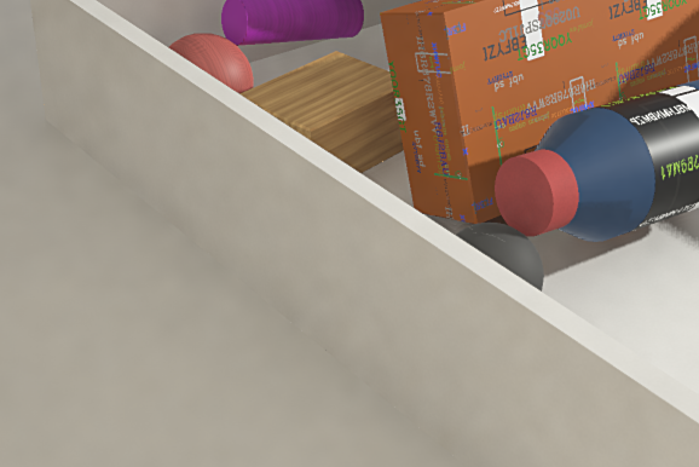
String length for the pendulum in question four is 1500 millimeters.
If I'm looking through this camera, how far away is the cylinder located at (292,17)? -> 617 millimeters.
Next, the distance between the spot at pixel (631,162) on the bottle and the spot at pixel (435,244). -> 111 millimeters.
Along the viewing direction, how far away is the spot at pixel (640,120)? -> 491 millimeters.
